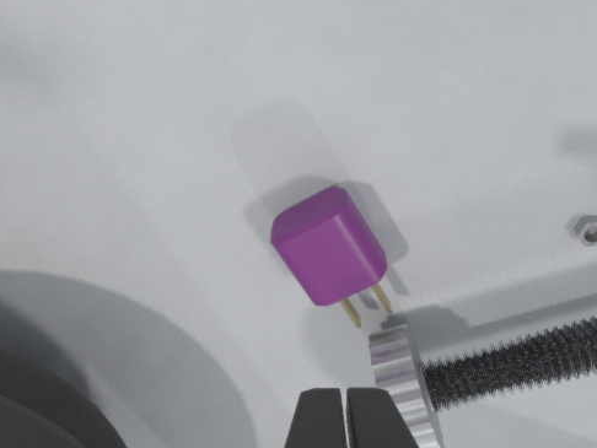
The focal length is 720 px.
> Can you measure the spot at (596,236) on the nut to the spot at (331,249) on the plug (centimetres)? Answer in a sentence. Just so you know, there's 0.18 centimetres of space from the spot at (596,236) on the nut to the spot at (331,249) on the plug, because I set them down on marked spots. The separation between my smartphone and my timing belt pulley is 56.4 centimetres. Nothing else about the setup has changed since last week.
About 9.6 centimetres, going by the photo. Is 0.18 centimetres a typo?
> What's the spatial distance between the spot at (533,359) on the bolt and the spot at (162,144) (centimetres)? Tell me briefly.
Somewhere around 14.7 centimetres.
